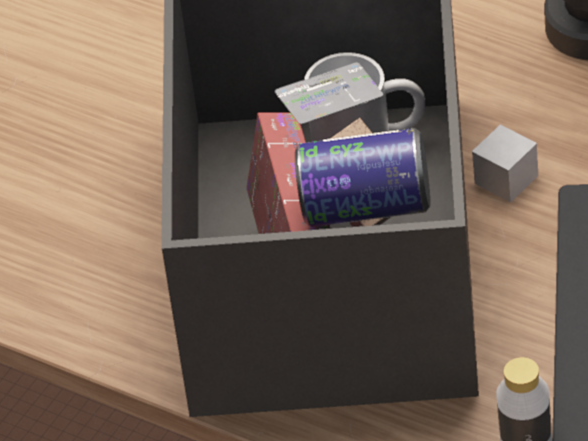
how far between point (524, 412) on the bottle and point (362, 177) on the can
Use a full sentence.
The vector from point (524, 412) on the bottle to point (362, 177) on the can has a length of 0.25 metres.
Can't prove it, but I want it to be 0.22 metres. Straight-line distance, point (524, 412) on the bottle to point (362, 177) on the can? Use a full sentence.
The Euclidean distance from point (524, 412) on the bottle to point (362, 177) on the can measures 0.25 metres.
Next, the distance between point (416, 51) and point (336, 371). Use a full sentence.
The vector from point (416, 51) to point (336, 371) has a length of 0.38 metres.
